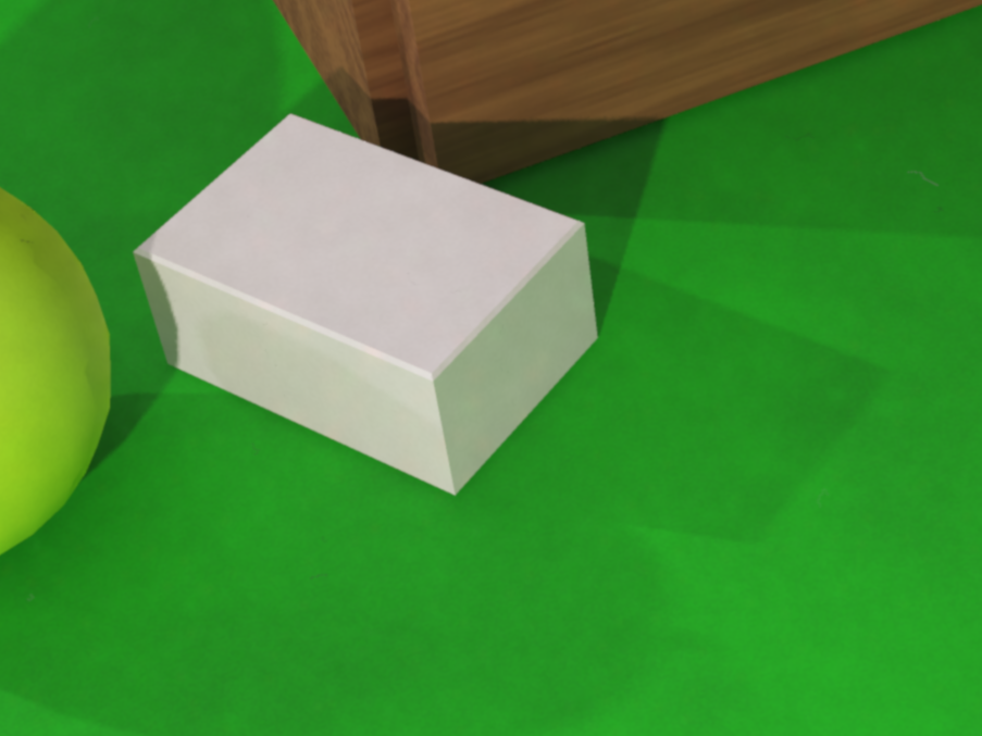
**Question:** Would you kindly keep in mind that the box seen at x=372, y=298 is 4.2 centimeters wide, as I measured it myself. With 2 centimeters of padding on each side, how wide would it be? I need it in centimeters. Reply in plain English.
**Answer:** That would be 8.2 centimeters.

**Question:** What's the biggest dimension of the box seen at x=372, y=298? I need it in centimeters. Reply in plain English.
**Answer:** The longest visible dimension of the box seen at x=372, y=298 is 6 centimeters.

